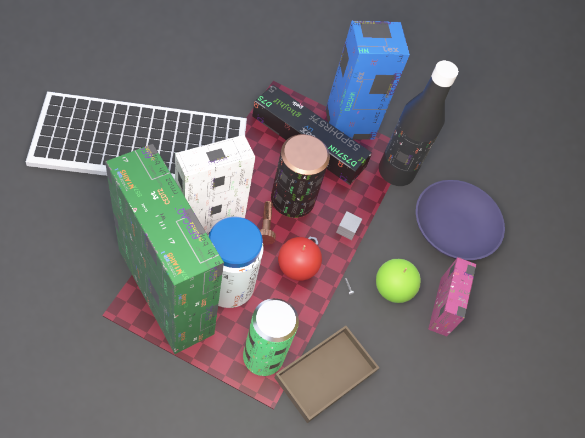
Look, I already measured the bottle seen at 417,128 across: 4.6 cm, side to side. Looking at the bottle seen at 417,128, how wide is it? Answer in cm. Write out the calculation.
True span ≈ 4.6 cm, as given
Answer: 4.6 cm
